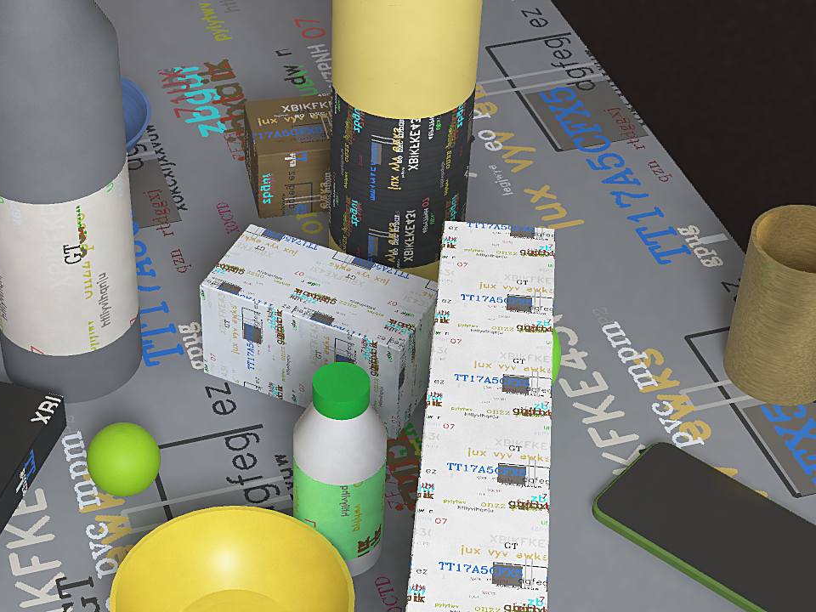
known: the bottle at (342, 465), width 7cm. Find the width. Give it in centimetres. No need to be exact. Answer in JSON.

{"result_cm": 7}

